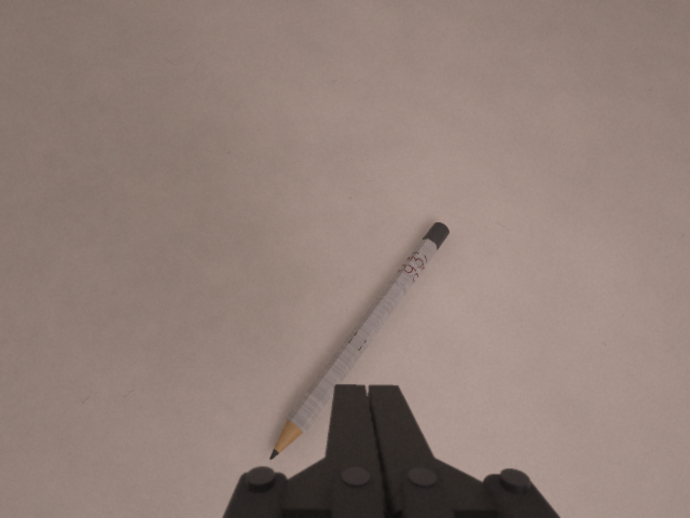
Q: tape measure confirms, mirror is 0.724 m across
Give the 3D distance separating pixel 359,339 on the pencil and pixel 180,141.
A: 0.141 m.
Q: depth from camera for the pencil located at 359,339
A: 0.185 m.
